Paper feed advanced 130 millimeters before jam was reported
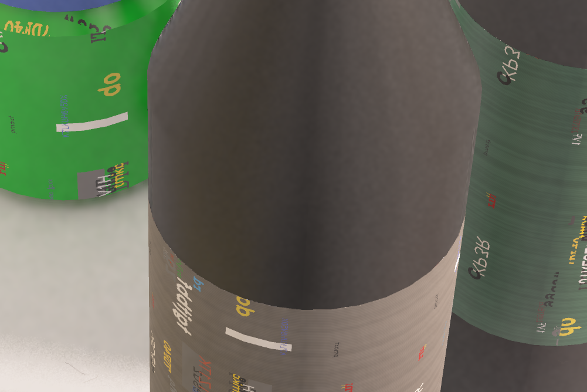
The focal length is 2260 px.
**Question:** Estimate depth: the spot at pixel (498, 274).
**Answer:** Its depth is about 635 millimeters.

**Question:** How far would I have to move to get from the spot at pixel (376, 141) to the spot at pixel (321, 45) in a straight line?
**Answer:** About 26 millimeters.

